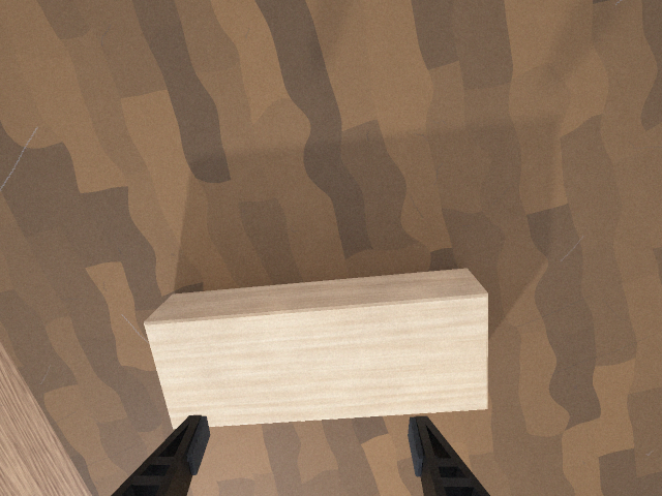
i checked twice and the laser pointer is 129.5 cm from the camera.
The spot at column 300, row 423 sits 21.1 cm from the camera.
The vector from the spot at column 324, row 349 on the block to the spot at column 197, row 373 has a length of 5.6 cm.
